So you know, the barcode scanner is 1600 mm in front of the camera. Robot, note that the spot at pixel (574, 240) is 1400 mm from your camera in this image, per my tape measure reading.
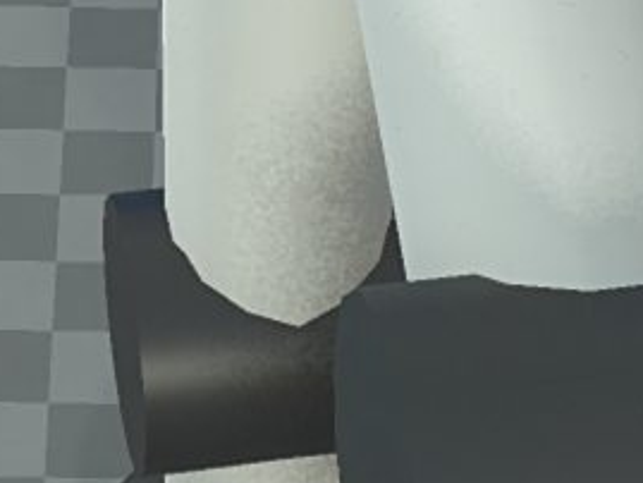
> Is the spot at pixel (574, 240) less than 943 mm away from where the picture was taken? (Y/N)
N
